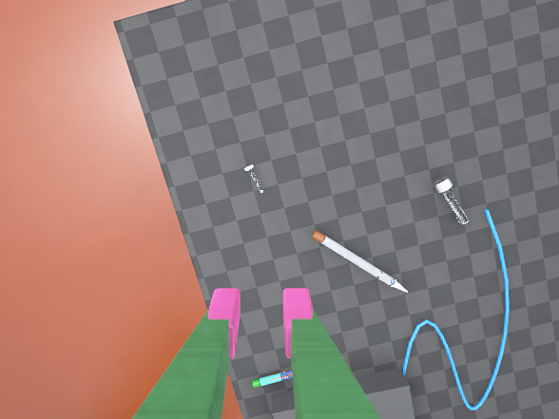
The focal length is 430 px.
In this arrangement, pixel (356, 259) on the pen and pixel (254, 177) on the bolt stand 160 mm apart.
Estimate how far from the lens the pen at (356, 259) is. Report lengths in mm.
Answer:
523 mm
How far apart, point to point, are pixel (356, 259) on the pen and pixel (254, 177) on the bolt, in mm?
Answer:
160 mm
